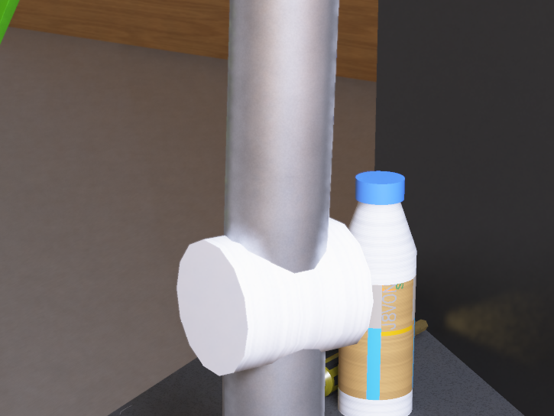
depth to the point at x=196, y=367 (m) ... 1.18
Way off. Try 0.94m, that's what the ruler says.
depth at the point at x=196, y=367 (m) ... 0.94
